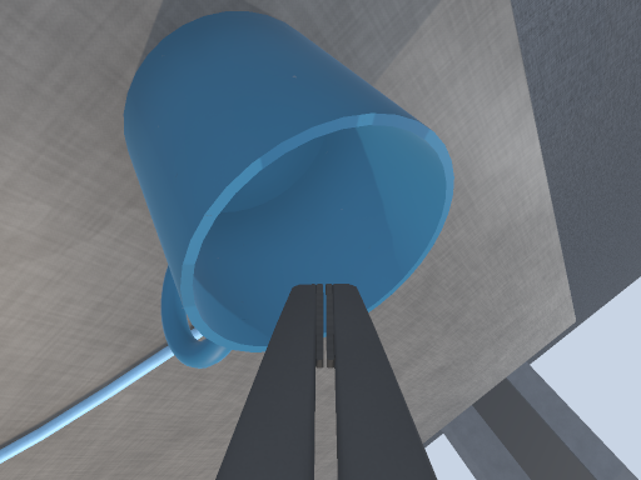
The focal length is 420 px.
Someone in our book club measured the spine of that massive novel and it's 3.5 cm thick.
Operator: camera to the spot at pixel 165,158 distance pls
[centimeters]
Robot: ~11.4 cm.
